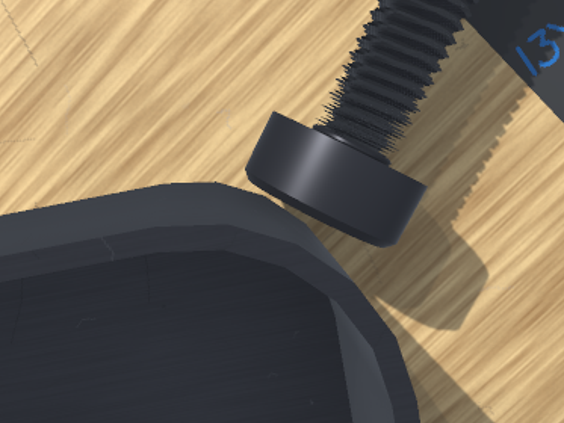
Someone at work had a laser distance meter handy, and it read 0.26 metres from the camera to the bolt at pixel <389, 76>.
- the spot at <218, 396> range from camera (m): 0.3
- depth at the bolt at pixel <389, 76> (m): 0.26
